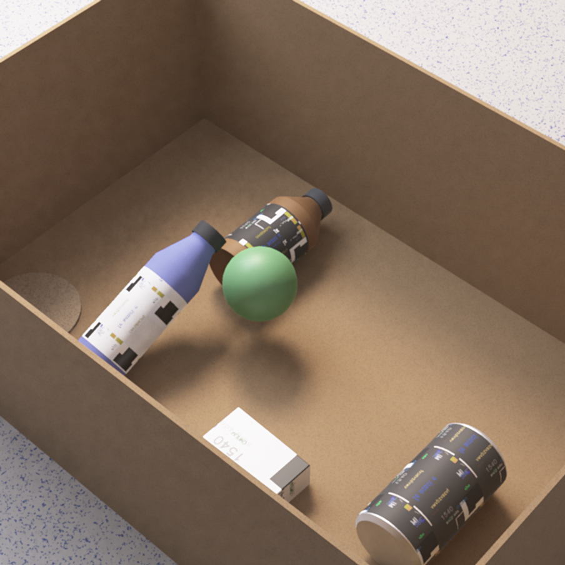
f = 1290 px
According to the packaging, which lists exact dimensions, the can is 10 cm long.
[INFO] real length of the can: 10 cm.
